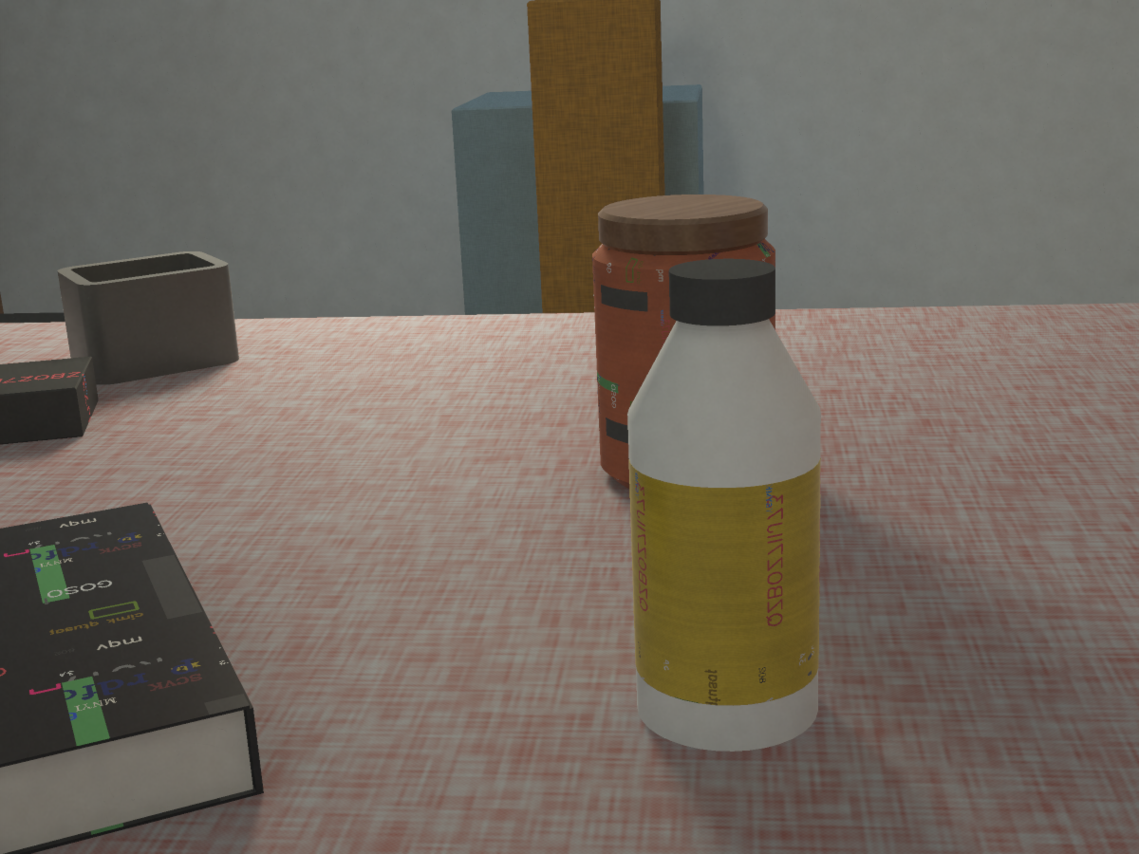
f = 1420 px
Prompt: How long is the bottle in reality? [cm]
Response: 14.3 centimeters

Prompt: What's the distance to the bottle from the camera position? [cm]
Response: 39.5 centimeters

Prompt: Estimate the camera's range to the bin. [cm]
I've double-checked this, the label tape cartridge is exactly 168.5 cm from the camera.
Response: 85.1 centimeters

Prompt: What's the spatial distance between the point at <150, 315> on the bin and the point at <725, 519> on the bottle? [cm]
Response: 55 centimeters

